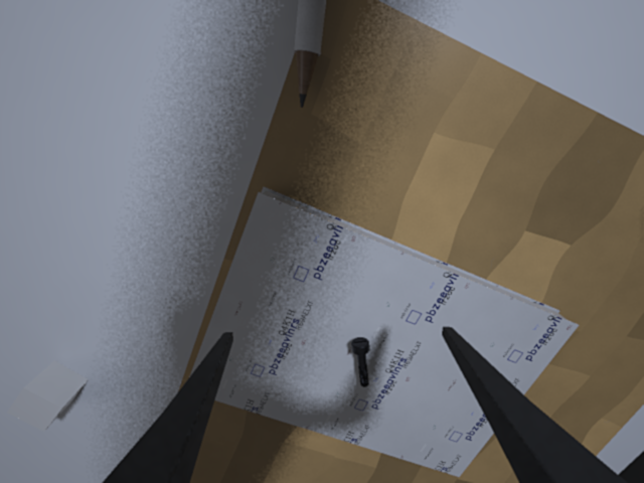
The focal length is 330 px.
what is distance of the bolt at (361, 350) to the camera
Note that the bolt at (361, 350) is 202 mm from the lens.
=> 202 mm
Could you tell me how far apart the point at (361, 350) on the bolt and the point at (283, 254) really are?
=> 76 mm
